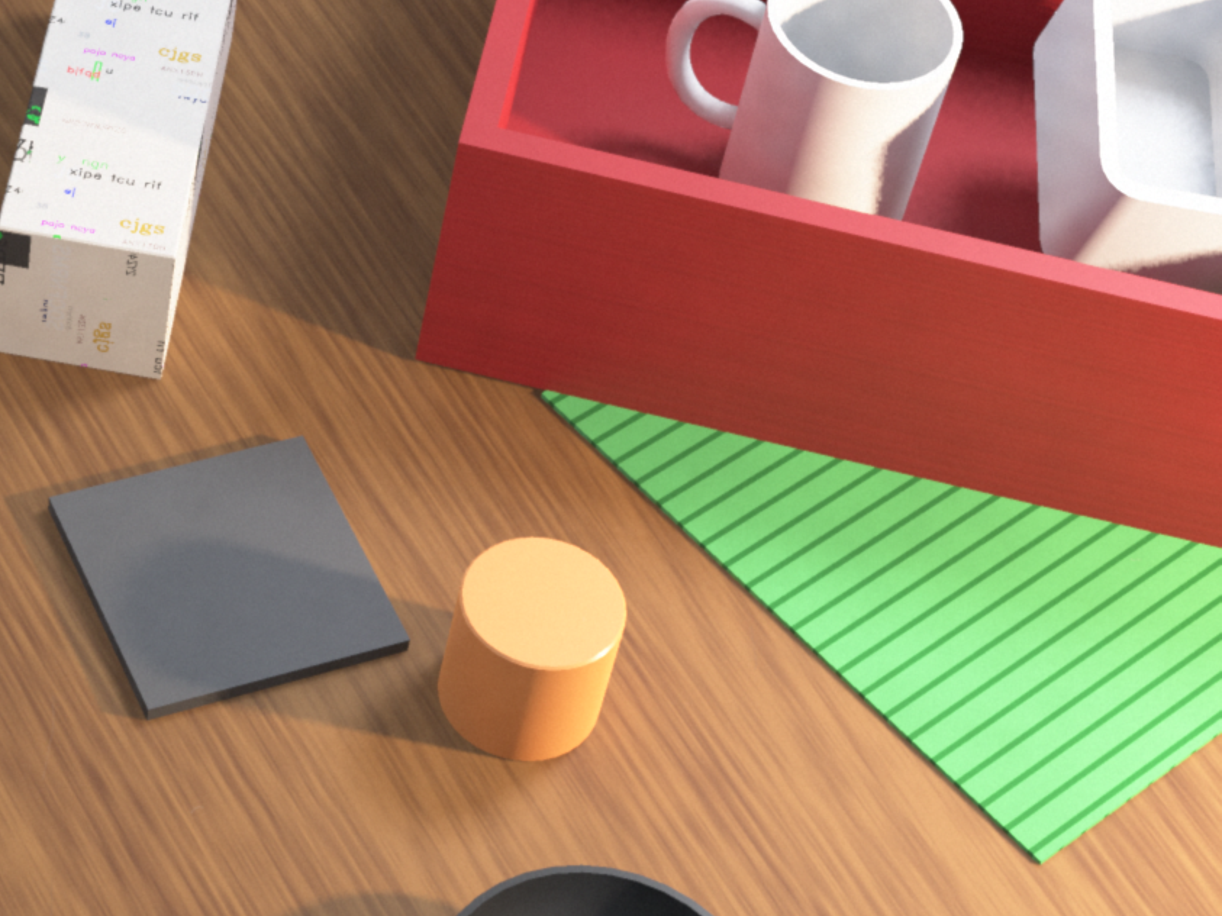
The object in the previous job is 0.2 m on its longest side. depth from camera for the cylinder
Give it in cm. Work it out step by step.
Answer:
True size ≈ 5.8 cm
Opposite edges: (450, 629), (611, 669)
Size in the image = √((611 - 450)² + (669 - 629)²) = 166 px
Focal length ≈ 3660 px
Distance = focal length · true size / size in the image = 3660 · 5.8 / 166 = 127.9 cm
